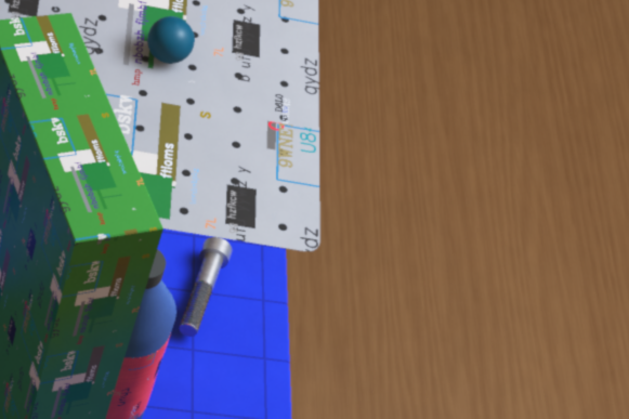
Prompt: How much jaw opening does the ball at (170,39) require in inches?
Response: Around 1.6 inches.

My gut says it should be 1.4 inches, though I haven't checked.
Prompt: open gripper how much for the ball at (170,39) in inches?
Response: Around 1.6 inches.

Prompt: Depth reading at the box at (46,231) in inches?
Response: Around 44.8 inches.

